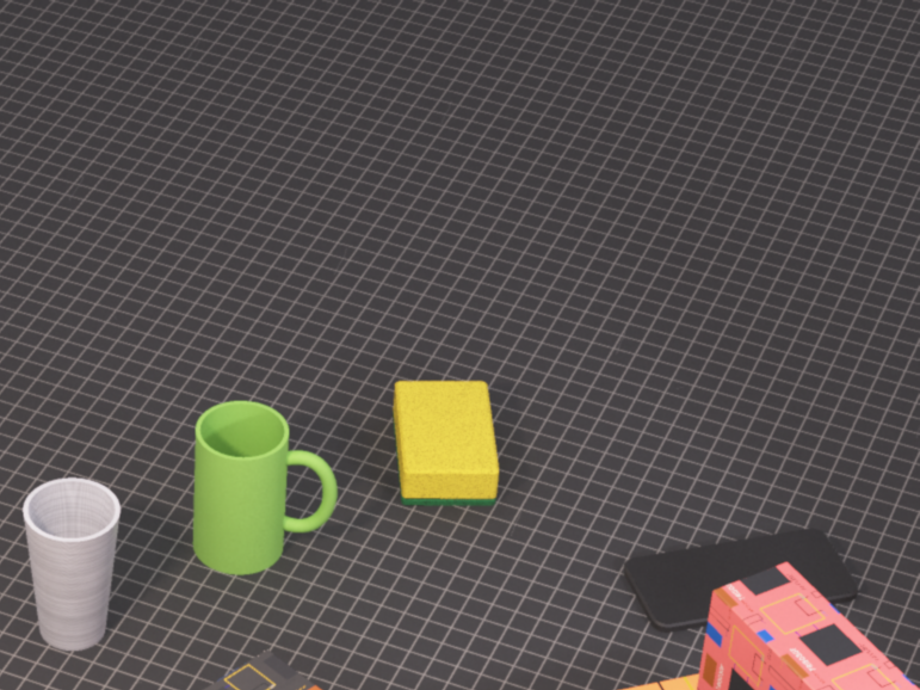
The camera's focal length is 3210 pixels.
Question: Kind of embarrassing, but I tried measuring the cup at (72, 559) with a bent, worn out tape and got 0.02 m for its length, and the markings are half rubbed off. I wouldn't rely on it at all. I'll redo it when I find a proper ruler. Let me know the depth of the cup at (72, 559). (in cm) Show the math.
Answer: Physical size ≈ 12.0 cm
Edge pixels: (72, 479), (72, 650)
Apparent size = 650 - 479 = 171 px
Depth = focal length · physical size / apparent size = 3210 · 12.0 / 171 = 225.3 cm
